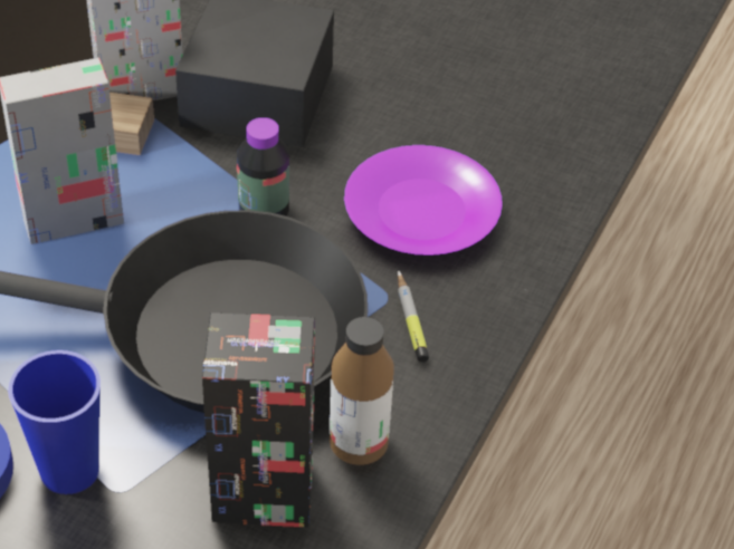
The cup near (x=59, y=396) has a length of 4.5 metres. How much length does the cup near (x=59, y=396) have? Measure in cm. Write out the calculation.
4.5 metres can't be right, so I'll go by the picture.
Distance ≈ 126.9 cm
Opposite edges: (54, 350), (54, 491)
Size in the image = 491 - 350 = 141 px
Focal length ≈ 1520 px
Real size = distance * size in the image / focal length = 126.9 * 141 / 1520 = 11.8 cm
